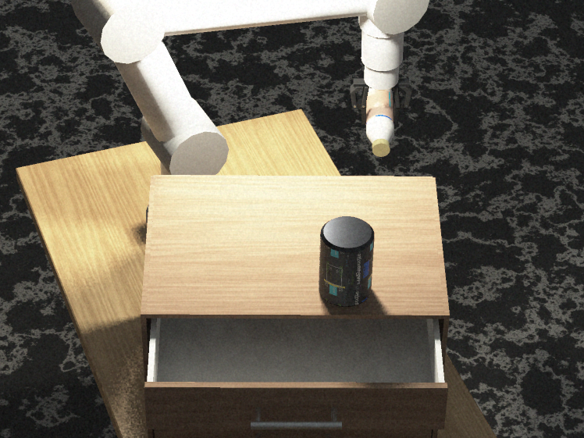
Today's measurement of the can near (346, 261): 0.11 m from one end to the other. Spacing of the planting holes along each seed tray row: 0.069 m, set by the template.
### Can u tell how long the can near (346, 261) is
0.11 m.

